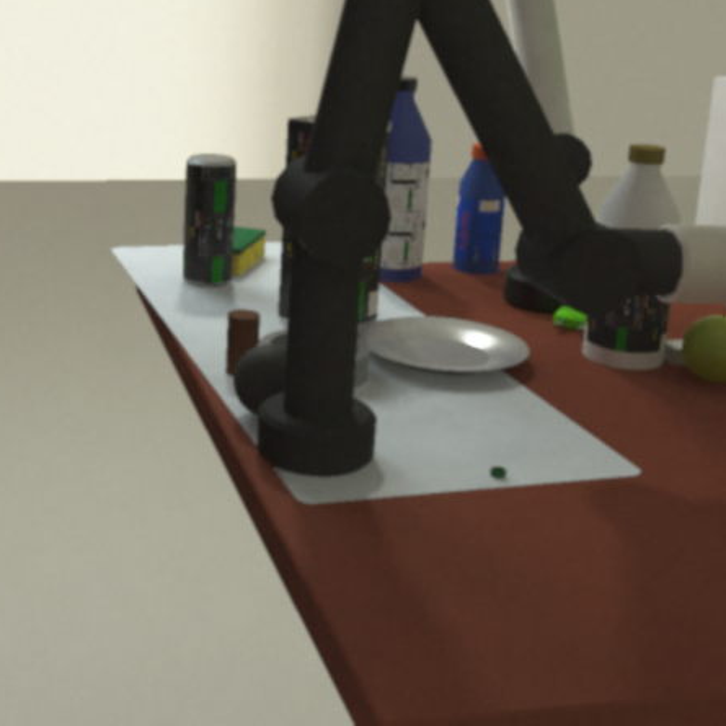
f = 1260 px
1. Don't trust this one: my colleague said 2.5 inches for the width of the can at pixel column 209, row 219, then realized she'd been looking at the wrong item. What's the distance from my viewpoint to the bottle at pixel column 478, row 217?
~54.6 inches
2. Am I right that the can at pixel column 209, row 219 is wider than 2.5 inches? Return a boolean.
false
